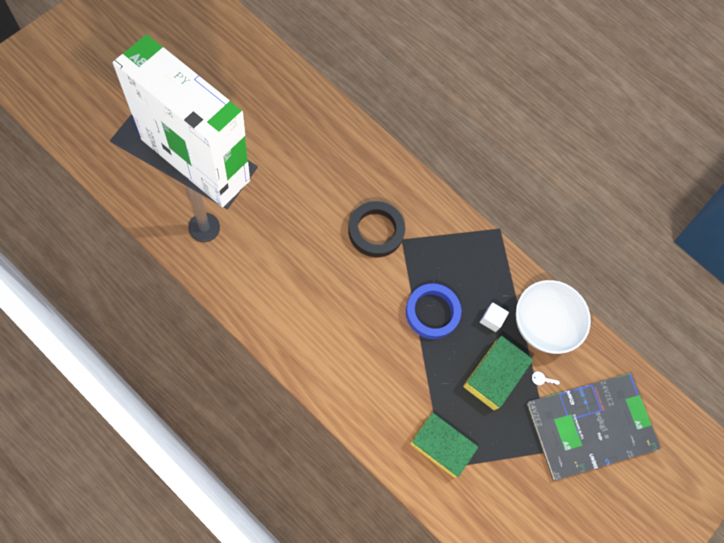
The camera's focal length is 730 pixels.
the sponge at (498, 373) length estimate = 12 cm
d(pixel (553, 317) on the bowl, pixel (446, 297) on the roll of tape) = 22 cm
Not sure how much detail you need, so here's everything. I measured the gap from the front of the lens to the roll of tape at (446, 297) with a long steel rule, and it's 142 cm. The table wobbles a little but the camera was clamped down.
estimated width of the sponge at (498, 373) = 8 cm
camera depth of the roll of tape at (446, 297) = 142 cm
